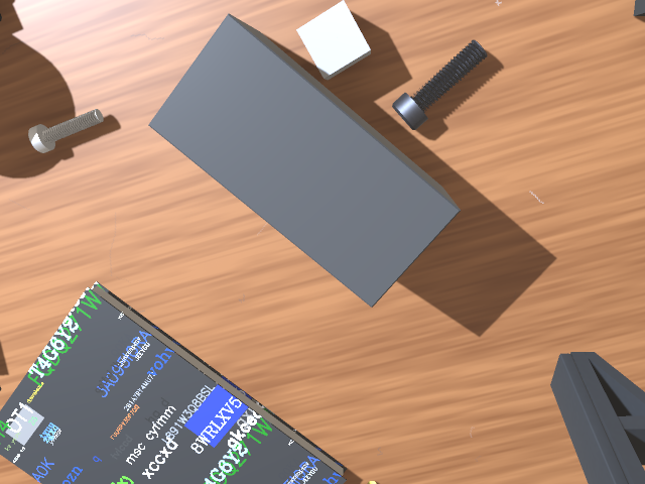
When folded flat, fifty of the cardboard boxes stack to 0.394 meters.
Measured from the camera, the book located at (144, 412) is 0.366 meters away.
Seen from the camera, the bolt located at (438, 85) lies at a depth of 0.306 meters.
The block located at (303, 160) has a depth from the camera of 0.261 meters.
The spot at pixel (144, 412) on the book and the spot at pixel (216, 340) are 0.063 meters apart.
